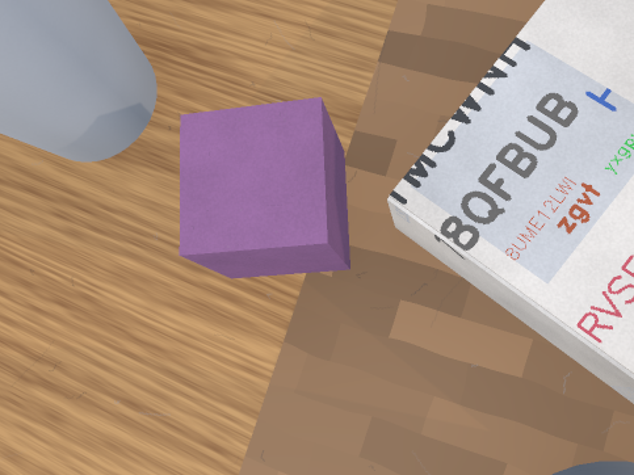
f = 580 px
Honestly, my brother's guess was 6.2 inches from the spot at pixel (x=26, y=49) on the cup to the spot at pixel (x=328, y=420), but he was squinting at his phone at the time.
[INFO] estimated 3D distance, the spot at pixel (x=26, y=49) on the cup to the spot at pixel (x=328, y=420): 5.4 inches
